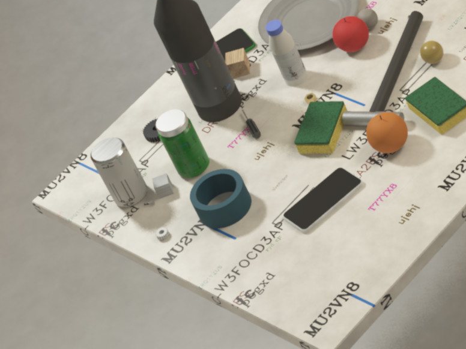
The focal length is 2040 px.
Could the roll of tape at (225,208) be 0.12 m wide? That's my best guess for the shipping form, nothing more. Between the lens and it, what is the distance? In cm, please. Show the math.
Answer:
True size ~ 9.8 cm
Endpoints: (196, 210), (246, 186)
Apparent size = sqrt((246 - 196)**2 + (210 - 186)**2) = 55 px
Depth = focal length * true size / apparent size = 2040 * 9.8 / 55 = 363.5 cm
